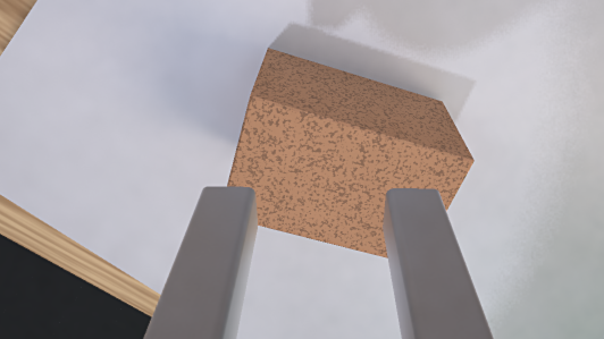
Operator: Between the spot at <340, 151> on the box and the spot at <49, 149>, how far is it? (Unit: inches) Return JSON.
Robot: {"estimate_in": 6.7}
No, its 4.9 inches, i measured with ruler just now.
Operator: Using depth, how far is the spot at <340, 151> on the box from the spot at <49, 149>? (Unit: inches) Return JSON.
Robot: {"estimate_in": 4.9}
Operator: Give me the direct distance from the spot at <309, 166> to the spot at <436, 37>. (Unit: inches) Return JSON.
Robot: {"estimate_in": 2.6}
